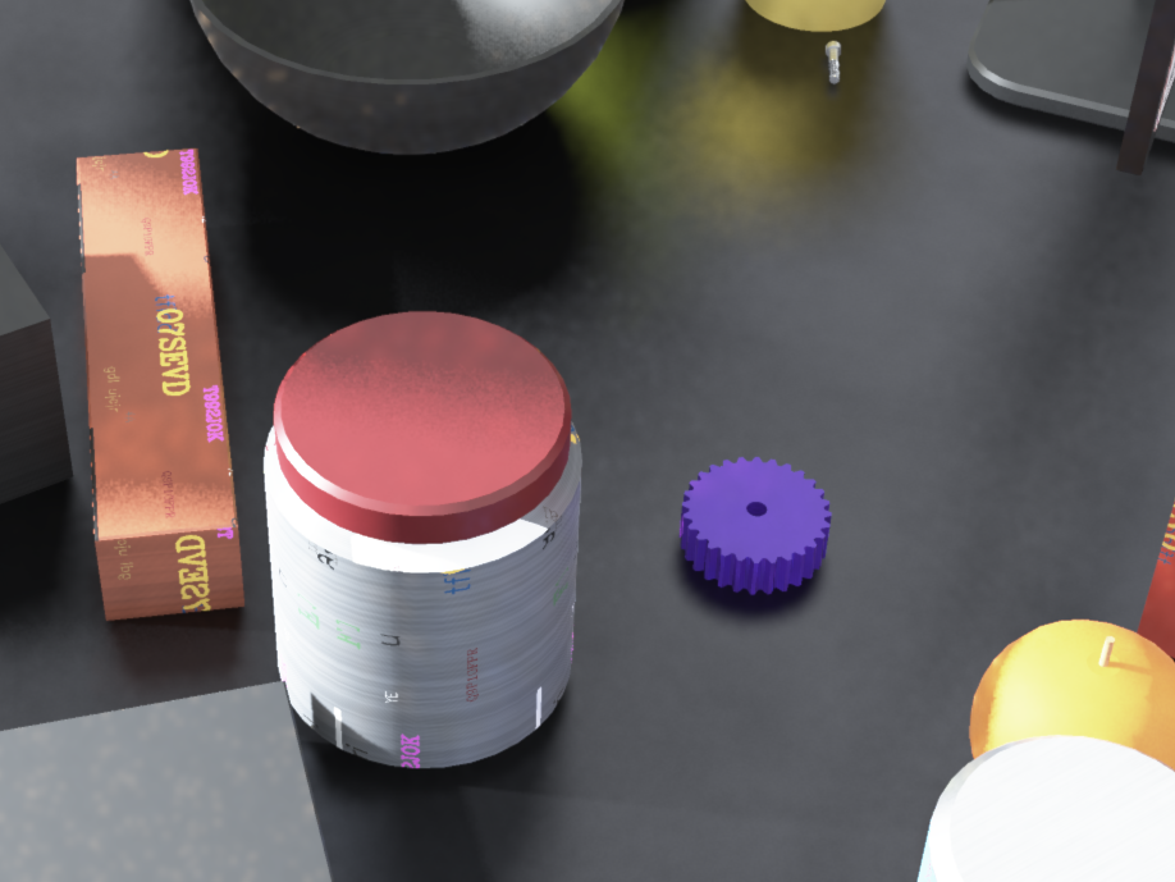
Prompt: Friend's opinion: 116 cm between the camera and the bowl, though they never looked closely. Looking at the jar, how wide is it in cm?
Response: 9 cm

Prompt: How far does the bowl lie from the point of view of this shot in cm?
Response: 99 cm

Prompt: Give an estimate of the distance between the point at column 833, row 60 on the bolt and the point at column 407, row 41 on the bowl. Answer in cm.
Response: 17 cm

